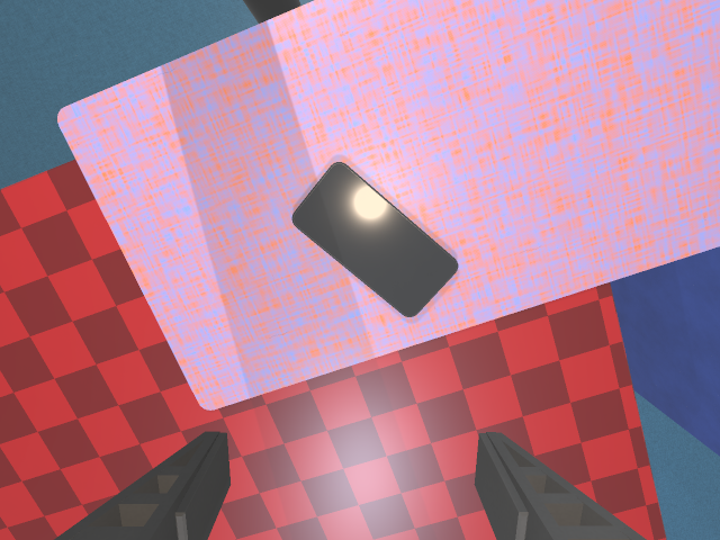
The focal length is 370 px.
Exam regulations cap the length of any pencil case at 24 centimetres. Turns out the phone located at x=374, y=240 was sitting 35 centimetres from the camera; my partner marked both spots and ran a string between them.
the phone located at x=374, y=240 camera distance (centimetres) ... 35
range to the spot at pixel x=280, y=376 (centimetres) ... 39
